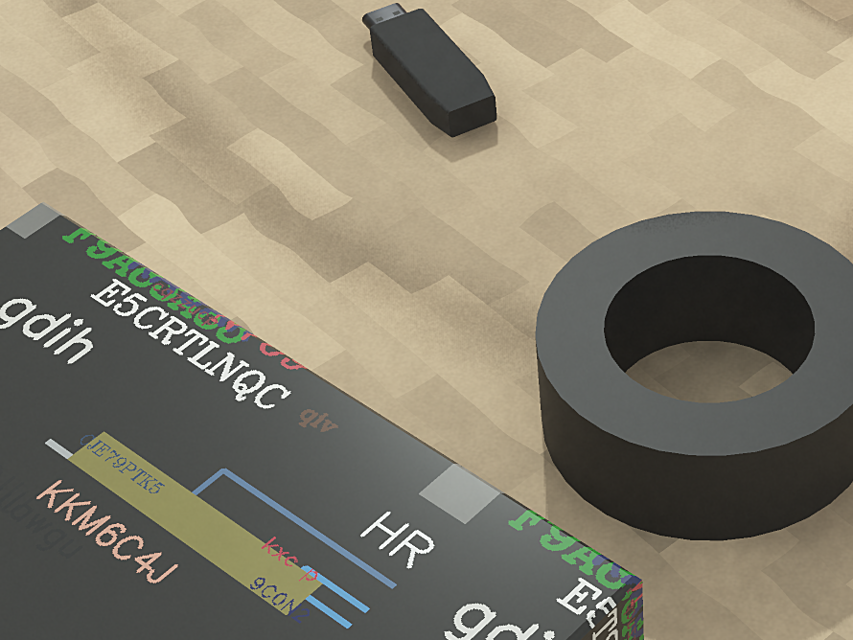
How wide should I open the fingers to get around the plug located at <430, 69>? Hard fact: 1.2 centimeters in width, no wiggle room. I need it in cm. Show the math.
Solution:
Real size ≈ 1.2 cm (from the question)
No estimate is needed, so the answer is 1.2 cm.
